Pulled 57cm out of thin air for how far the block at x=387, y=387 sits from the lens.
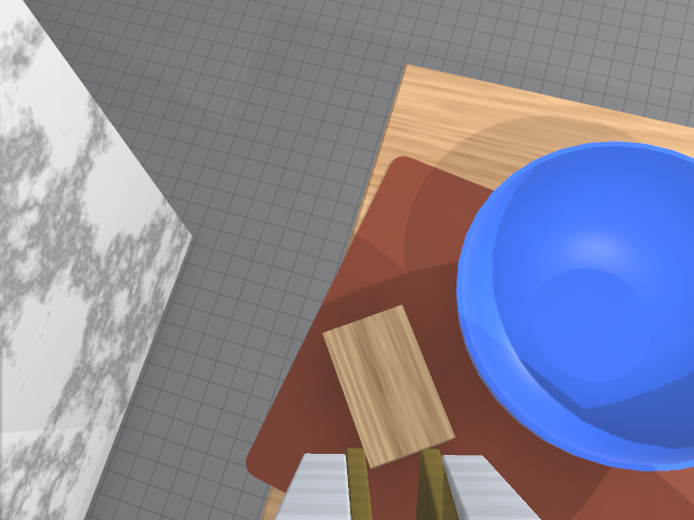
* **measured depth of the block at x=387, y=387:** 41.6cm
